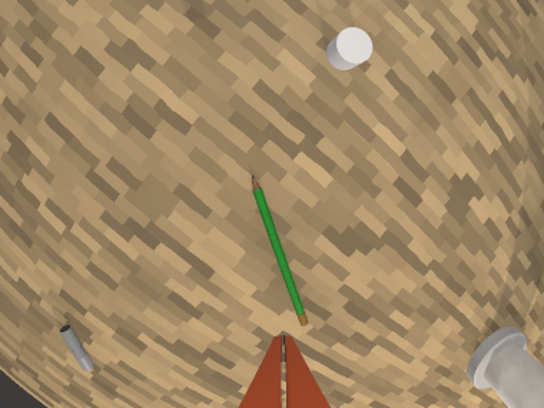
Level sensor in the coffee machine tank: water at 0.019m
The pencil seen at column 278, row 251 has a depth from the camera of 0.253m.
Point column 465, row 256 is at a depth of 0.278m.
